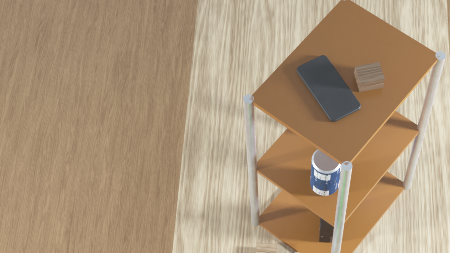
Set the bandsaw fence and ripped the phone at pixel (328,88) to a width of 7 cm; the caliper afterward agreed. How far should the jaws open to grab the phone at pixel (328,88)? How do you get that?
Physical size ≈ 7.0 cm, as given
Answer: 7.0 cm
